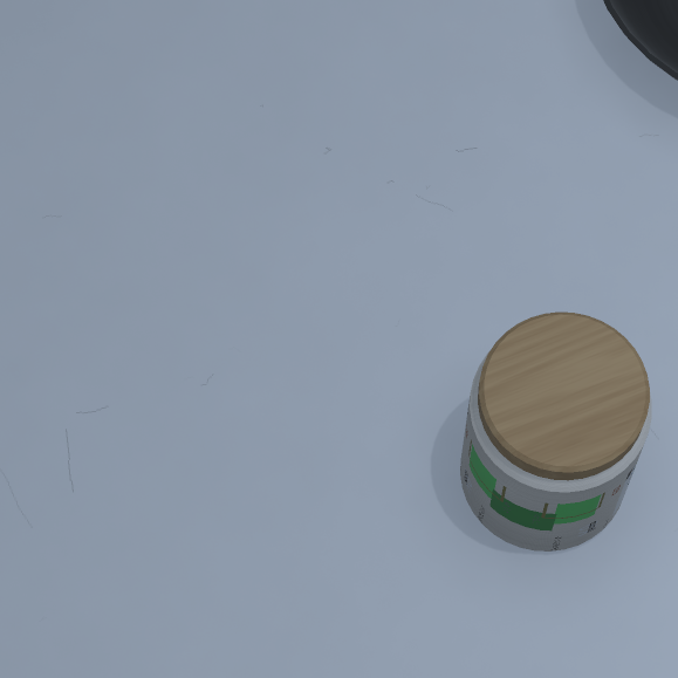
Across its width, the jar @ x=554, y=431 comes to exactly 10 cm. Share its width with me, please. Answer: 10 cm
